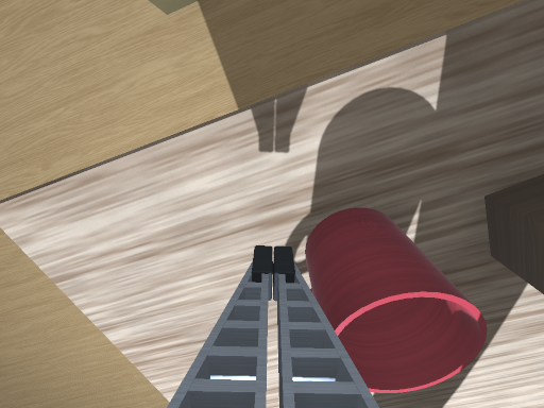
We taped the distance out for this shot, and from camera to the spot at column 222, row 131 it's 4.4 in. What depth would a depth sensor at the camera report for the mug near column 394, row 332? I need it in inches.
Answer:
4.6 in.
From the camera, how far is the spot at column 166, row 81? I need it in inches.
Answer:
24.2 in.
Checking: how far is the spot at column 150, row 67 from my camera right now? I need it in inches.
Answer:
23.7 in.
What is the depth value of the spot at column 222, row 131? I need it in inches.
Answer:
4.4 in.
